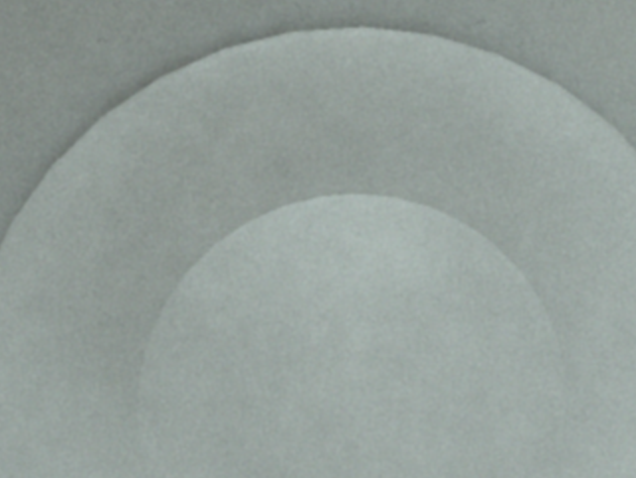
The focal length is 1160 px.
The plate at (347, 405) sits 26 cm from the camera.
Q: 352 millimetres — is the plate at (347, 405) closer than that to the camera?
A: yes
